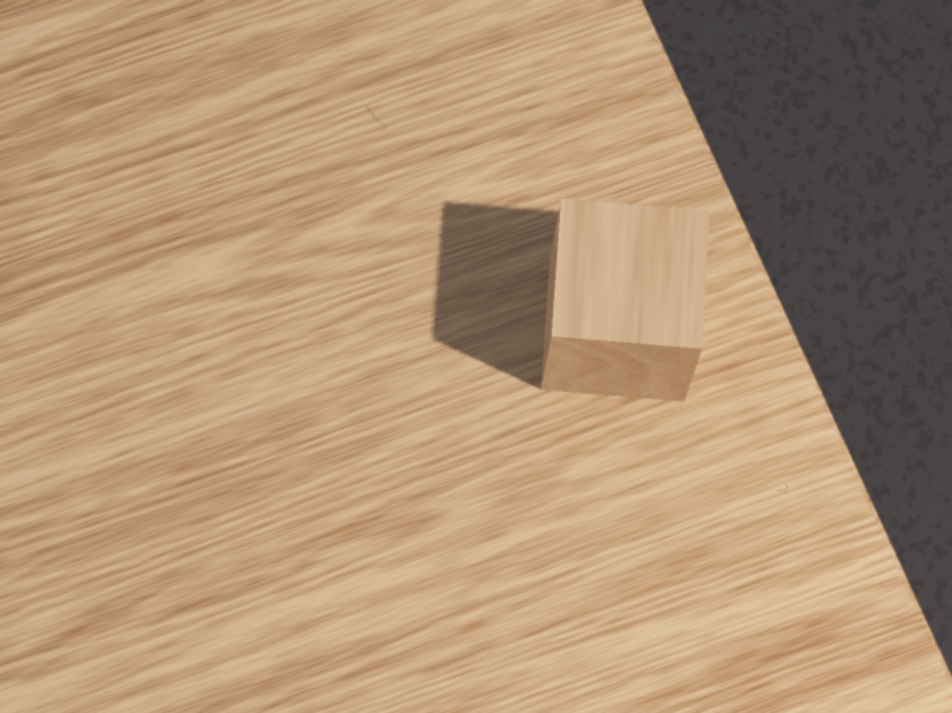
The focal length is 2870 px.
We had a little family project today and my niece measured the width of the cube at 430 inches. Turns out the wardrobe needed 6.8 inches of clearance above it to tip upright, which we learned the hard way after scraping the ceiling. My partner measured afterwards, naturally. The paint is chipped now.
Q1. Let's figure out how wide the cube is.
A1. I think there's been a mix-up: it looks like 1.8 inches, not 430 inches.

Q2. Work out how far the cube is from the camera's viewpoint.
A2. 33.9 inches

